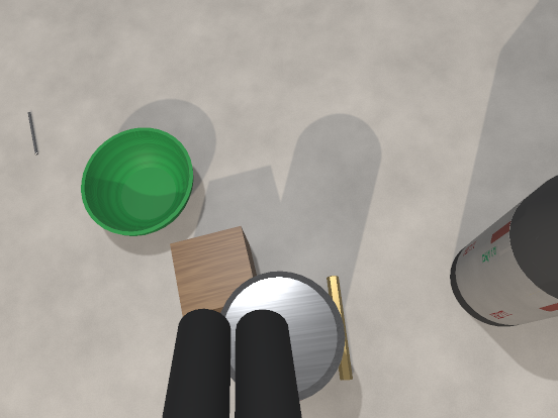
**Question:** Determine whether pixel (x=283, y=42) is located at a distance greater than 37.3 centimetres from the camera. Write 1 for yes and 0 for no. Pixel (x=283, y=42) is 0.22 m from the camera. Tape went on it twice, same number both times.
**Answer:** 0.

